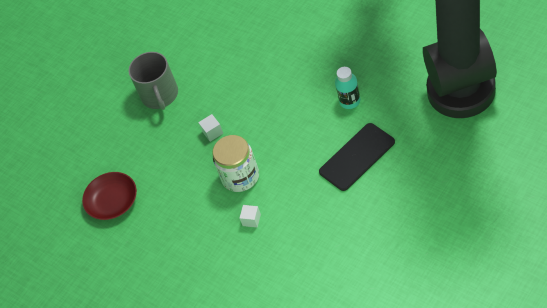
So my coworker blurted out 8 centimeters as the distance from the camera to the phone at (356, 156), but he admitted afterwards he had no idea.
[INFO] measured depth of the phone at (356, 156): 226 centimeters.
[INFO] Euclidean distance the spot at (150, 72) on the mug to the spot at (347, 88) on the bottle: 46 centimeters.
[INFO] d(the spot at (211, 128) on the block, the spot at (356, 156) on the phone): 32 centimeters.
